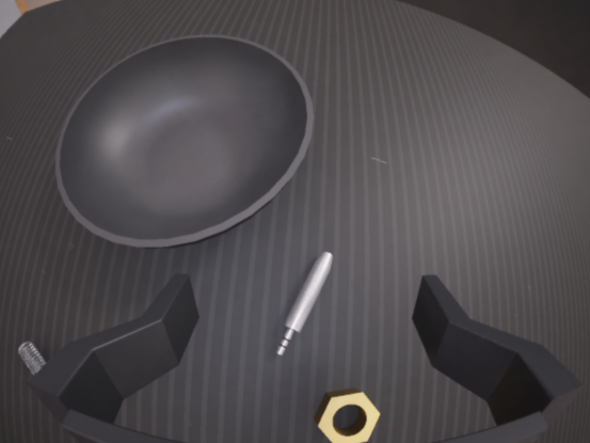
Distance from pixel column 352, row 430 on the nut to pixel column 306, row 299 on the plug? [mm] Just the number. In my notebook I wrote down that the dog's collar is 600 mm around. 70
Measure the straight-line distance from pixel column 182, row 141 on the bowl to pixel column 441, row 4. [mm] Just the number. 521
